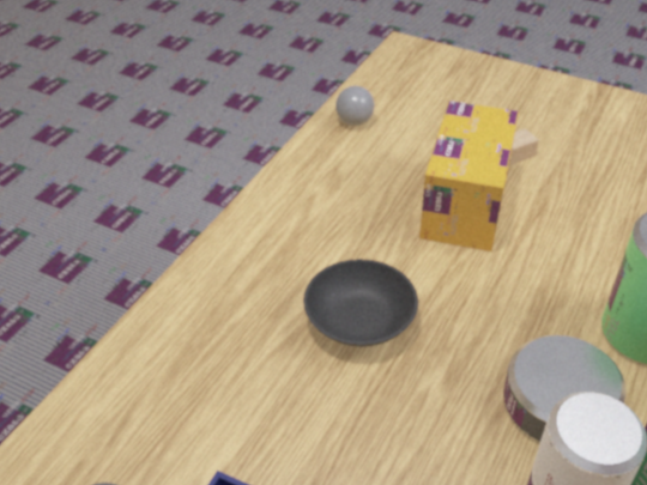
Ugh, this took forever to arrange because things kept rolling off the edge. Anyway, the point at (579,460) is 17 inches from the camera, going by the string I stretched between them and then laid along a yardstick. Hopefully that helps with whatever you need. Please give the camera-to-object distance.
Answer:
17 inches
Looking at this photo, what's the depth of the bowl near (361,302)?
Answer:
roughly 27.6 inches
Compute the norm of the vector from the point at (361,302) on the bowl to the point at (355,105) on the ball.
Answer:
roughly 10.5 inches
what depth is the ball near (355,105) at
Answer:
roughly 34.4 inches
